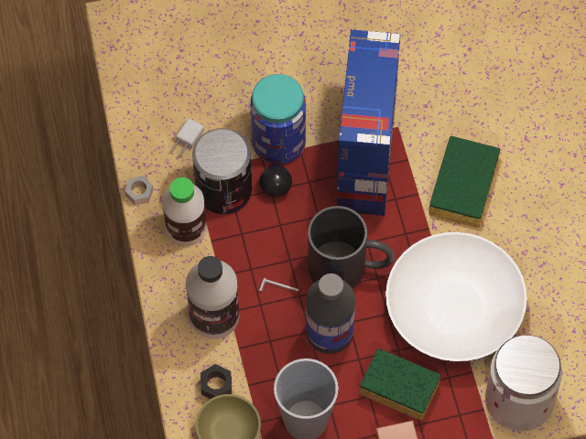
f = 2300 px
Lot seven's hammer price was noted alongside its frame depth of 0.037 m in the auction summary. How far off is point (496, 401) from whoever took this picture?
2.83 m
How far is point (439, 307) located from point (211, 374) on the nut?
0.3 m
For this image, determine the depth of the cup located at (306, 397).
2.89 m
